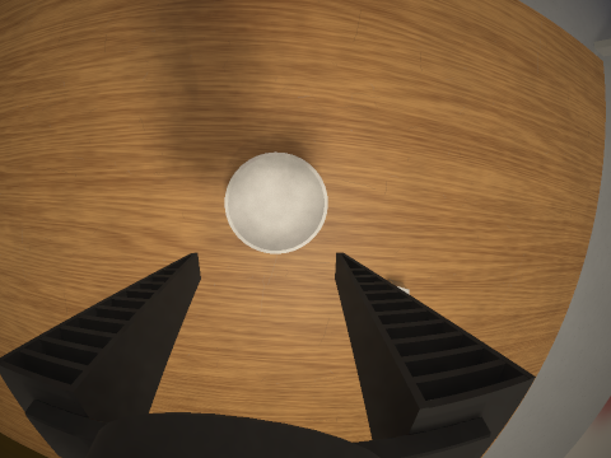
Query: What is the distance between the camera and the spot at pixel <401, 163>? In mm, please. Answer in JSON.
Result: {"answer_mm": 280}
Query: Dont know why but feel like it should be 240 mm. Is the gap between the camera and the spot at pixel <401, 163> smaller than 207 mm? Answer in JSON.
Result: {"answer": false}
